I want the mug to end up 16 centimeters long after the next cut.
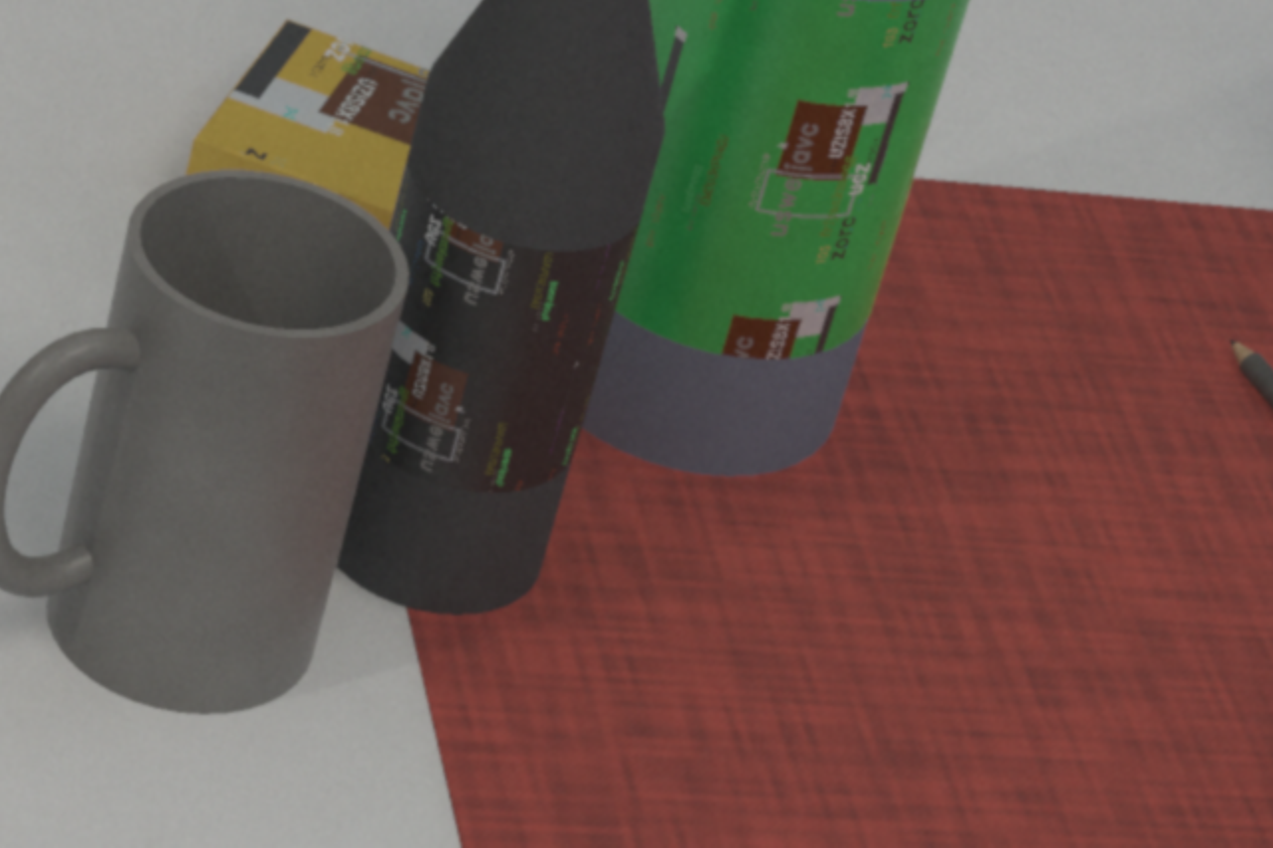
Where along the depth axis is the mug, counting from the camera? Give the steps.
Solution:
Actual size ~ 13.0 cm
Endpoints: (108, 689), (240, 172)
Size in the image = sqrt((240 - 108)**2 + (689 - 172)**2) = 534 px
Focal length ~ 4640 px
Depth = focal length * actual size / size in the image = 4640 * 13.0 / 534 = 113.0 cm
